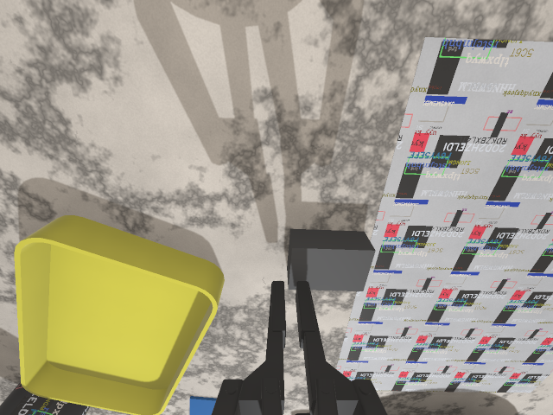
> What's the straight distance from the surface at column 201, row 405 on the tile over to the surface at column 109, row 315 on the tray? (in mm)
Roughly 154 mm.
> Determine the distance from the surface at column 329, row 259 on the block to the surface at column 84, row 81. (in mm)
approx 151 mm
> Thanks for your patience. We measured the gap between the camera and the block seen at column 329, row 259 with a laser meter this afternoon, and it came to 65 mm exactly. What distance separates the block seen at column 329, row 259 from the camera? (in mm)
65 mm.
